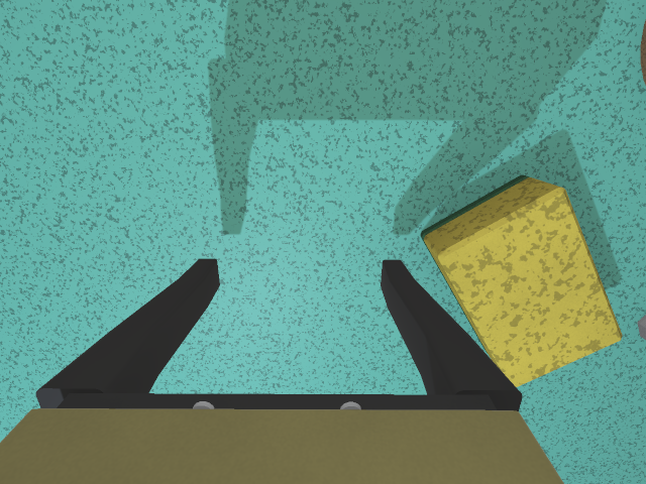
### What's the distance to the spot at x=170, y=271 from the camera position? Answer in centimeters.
Approx. 19.7 centimetres

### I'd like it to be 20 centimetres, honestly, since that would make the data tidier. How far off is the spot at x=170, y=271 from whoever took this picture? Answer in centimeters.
Approx. 19.7 centimetres

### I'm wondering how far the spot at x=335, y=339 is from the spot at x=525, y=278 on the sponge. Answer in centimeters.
Approx. 10.8 centimetres

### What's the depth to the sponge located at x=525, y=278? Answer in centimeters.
Approx. 16.3 centimetres

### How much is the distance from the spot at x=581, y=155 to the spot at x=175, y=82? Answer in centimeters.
Approx. 20.1 centimetres

